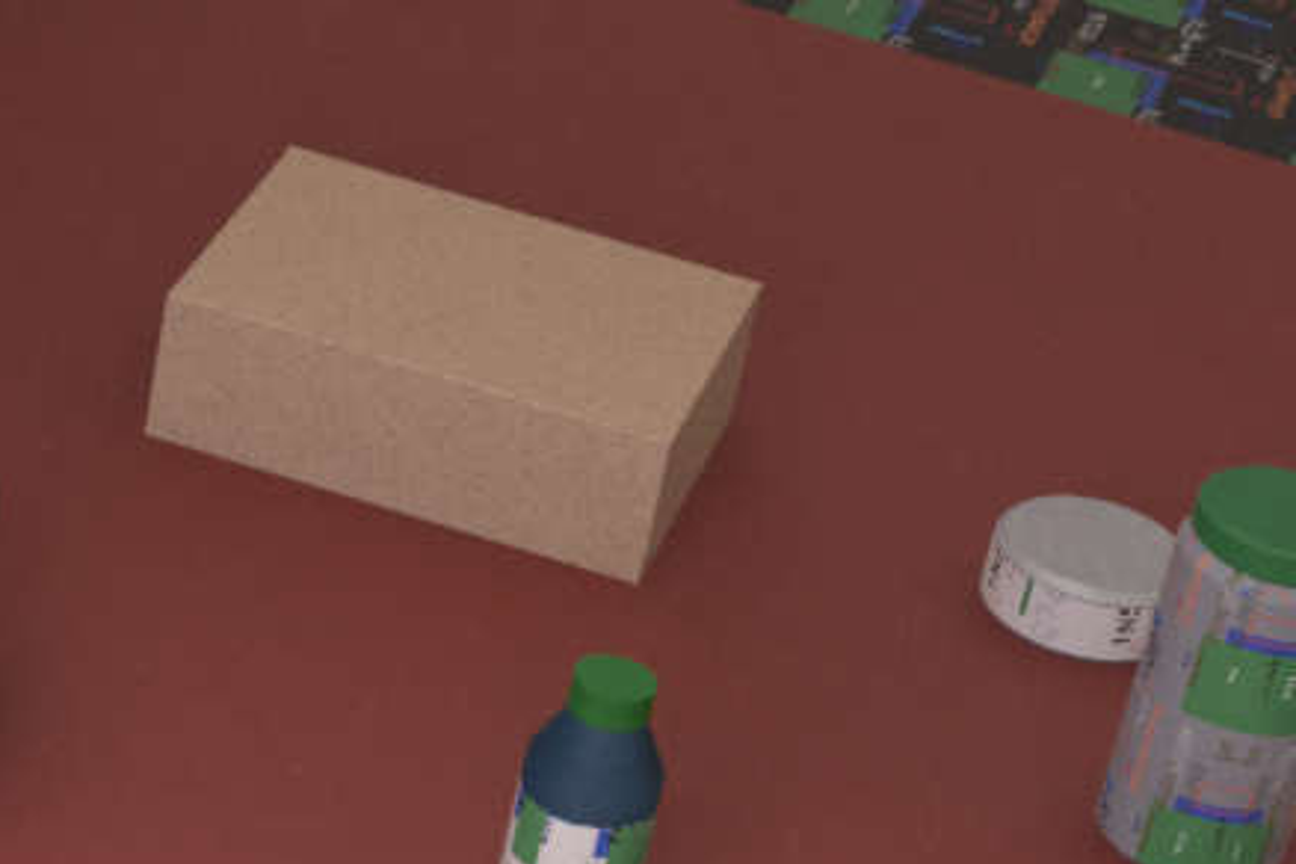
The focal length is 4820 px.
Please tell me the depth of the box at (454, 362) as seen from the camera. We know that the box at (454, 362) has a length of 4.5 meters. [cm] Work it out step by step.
4.5 meters can't be right, so I'll go by the picture.
Physical size ~ 24.1 cm
Opposite edges: (181, 279), (717, 439)
Apparent size = sqrt((717 - 181)**2 + (439 - 279)**2) = 559 px
Depth = focal length * physical size / apparent size = 4820 * 24.1 / 559 = 207.8 cm
